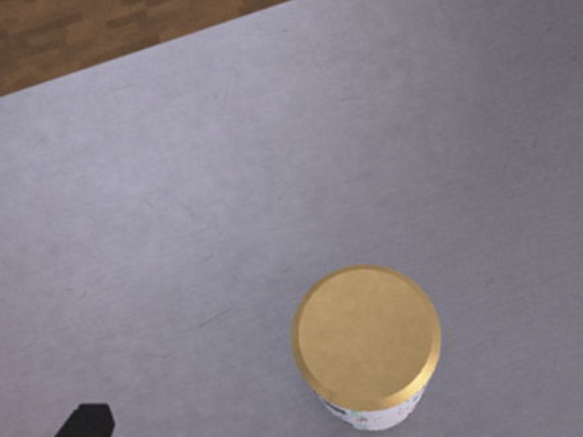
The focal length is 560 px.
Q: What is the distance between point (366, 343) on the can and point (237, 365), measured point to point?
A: Approximately 15.1 cm
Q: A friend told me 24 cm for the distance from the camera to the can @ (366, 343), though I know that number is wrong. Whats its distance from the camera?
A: Approximately 23.7 cm
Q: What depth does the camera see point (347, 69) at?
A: Approximately 45.3 cm
